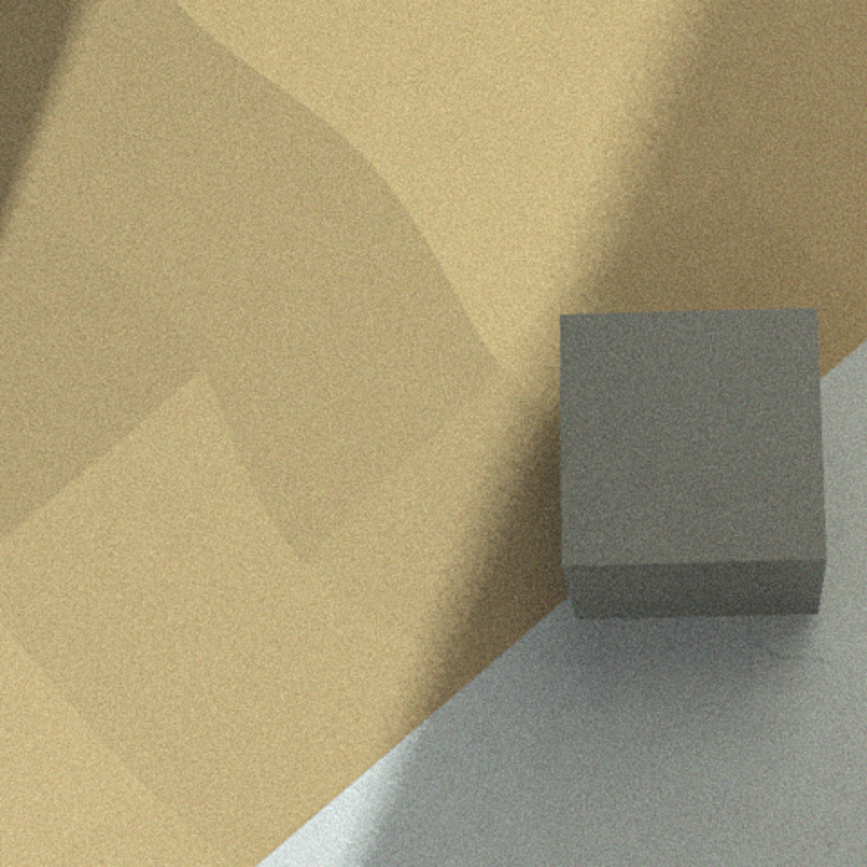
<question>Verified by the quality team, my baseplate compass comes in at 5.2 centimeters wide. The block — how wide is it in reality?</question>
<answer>The span of the block from edge to edge is 4 centimeters.</answer>
